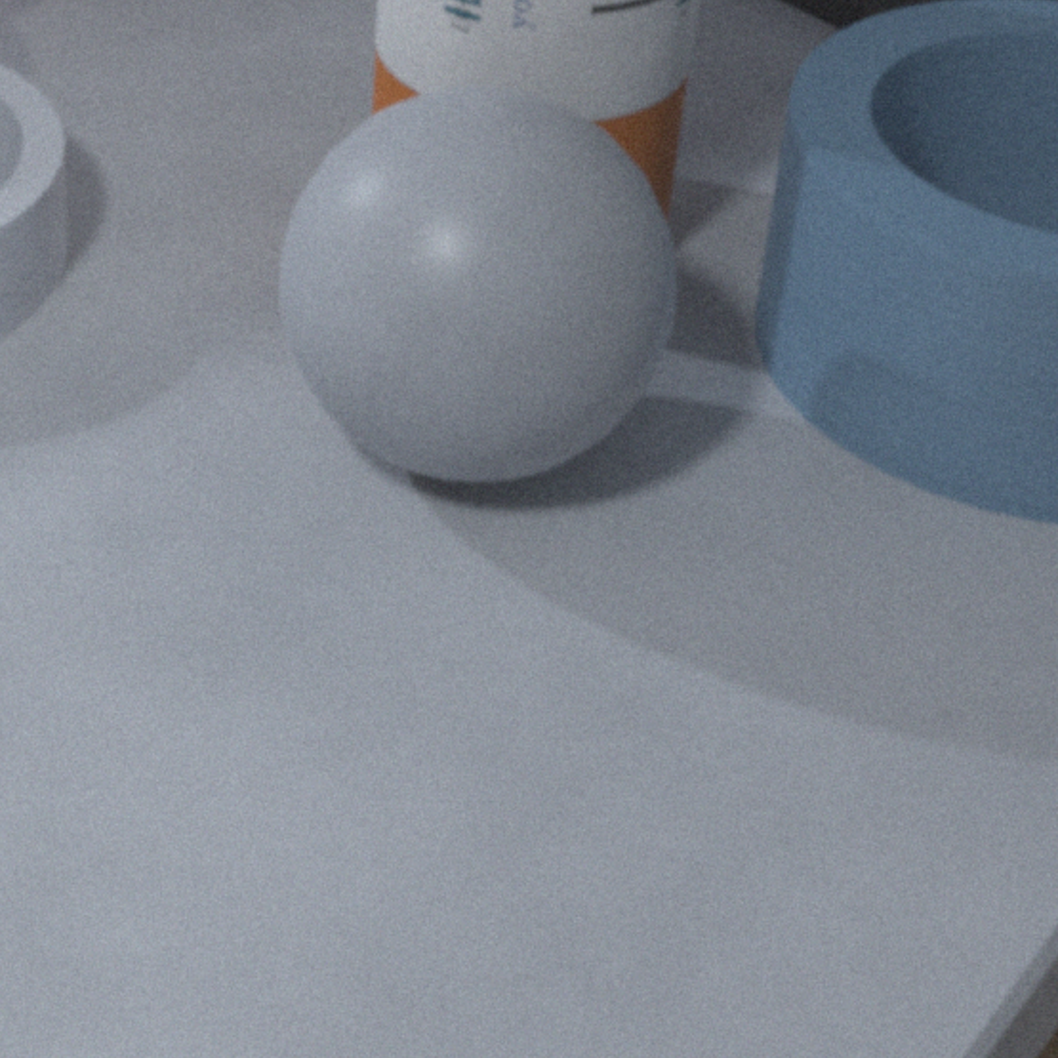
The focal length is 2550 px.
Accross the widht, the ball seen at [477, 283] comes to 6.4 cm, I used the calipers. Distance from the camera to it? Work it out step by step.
True size ≈ 6.4 cm (from the question)
Edges: (281, 284), (675, 284)
Apparent size = 675 - 281 = 394 px
Depth = focal length * true size / apparent size = 2550 * 6.4 / 394 = 41.4 cm
